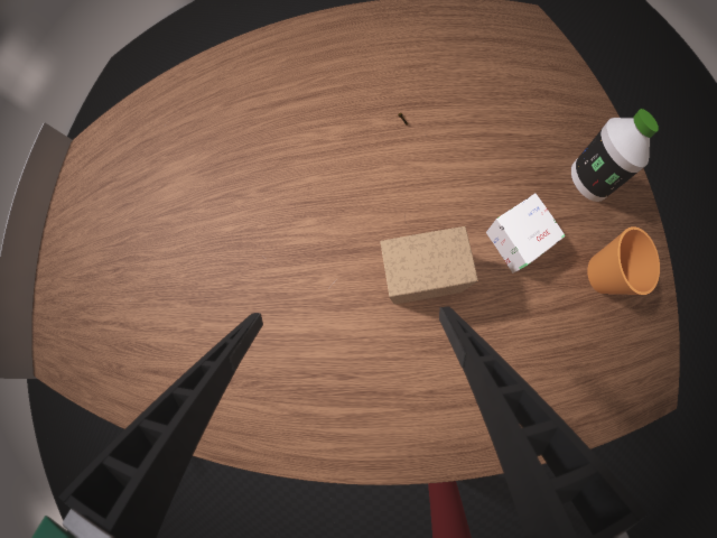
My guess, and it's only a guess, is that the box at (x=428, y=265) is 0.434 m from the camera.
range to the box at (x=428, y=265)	0.238 m
